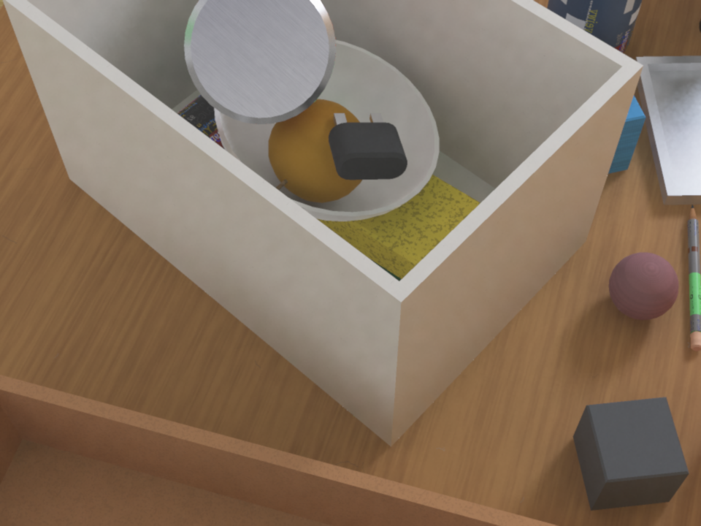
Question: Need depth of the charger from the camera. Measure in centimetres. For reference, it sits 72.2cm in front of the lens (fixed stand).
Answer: 72.2cm

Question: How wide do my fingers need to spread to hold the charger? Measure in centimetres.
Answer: 4.9cm

